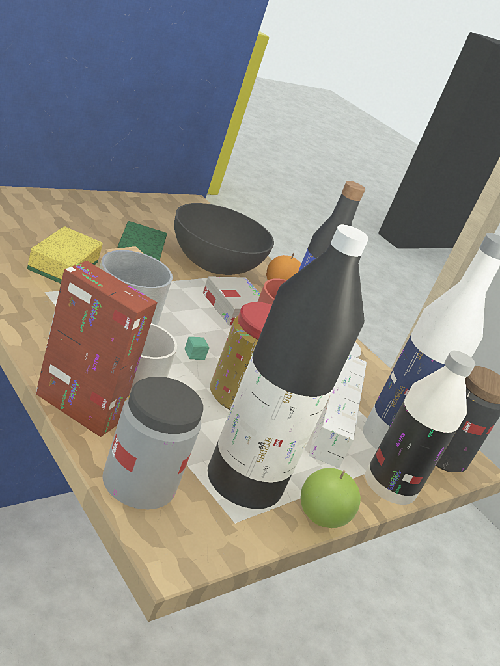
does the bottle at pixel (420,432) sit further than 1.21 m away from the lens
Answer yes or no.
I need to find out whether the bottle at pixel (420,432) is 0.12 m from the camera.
no
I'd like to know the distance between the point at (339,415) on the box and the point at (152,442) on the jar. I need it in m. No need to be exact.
about 0.29 m
